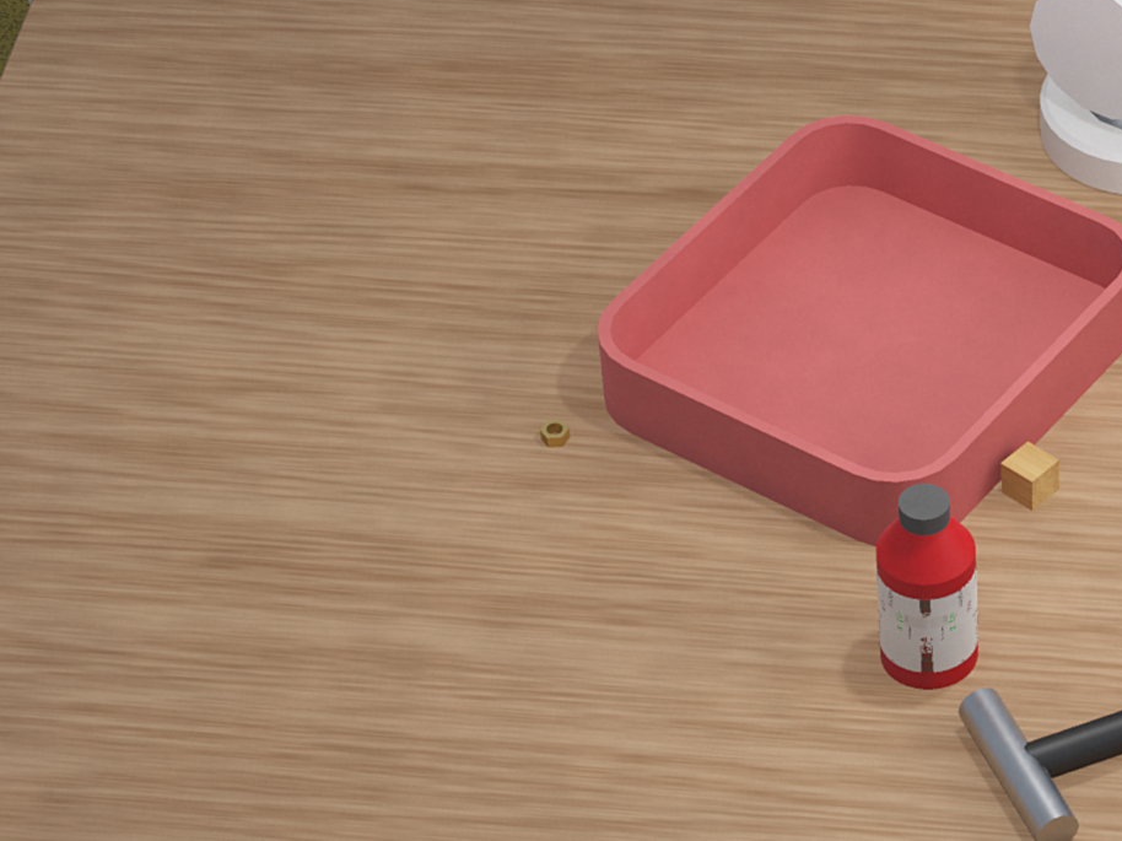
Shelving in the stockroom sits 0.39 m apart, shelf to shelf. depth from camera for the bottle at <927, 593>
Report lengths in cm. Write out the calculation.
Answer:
True size ~ 5.7 cm
Endpoints: (878, 588), (976, 584)
Size in pixels = sqrt((976 - 878)**2 + (588 - 584)**2) = 98 px
Focal length ~ 4800 px
Distance from the camera = focal length * true size / size in pixels = 4800 * 5.7 / 98 = 279.2 cm
